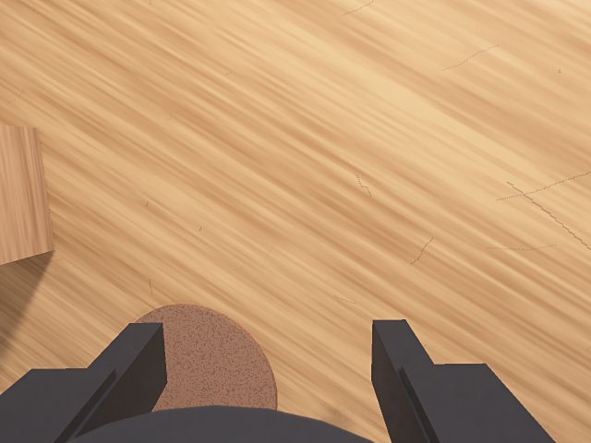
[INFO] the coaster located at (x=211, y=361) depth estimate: 8.6 inches
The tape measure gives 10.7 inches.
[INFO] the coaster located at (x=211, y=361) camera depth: 10.7 inches
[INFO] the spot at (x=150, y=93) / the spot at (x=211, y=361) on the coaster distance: 7.2 inches
